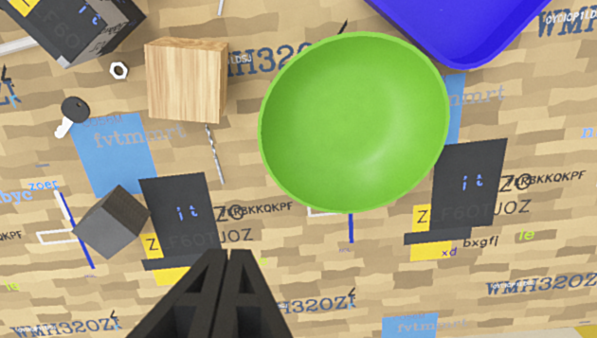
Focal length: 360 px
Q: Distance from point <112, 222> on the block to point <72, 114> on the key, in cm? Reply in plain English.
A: About 10.4 cm.
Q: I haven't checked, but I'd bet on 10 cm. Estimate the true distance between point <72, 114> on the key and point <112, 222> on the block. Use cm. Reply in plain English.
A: It comes to 10.4 cm.
